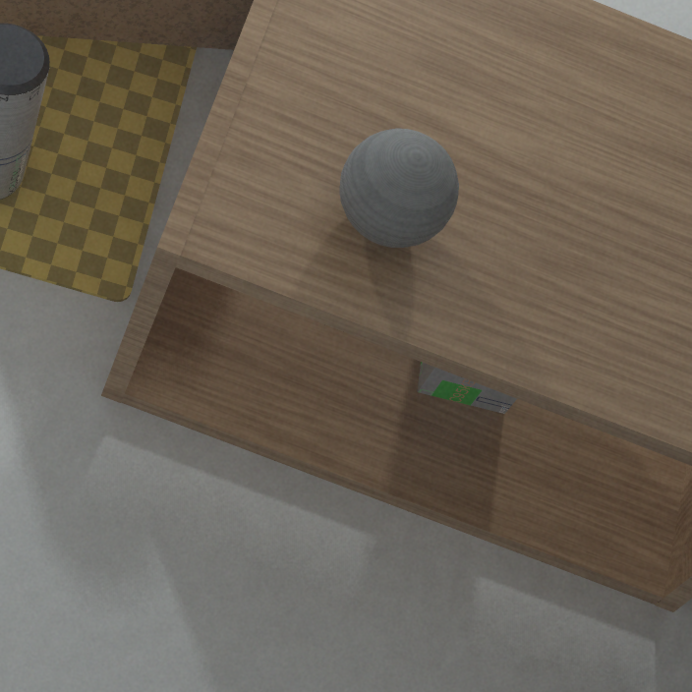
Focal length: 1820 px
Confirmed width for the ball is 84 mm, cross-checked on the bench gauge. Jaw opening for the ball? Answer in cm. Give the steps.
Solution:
True size ≈ 8.4 cm (given)
So the width is 8.4 cm.
